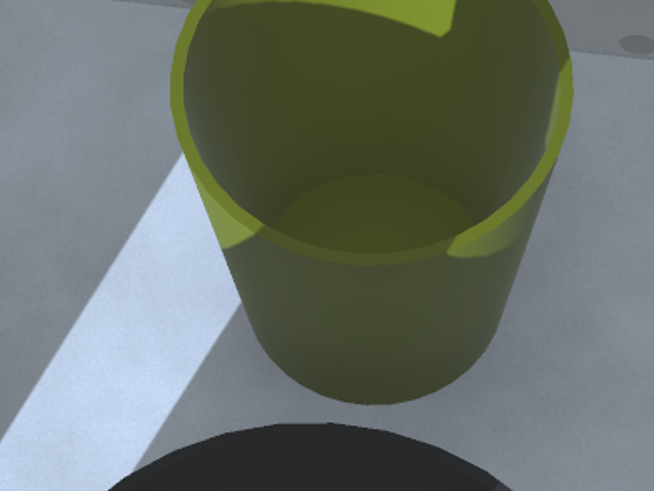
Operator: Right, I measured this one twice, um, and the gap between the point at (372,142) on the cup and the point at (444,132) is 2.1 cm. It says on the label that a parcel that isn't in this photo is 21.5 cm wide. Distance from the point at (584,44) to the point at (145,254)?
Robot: 35.8 cm
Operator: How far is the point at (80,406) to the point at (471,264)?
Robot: 12.7 cm
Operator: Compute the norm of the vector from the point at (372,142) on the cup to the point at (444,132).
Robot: 2.1 cm
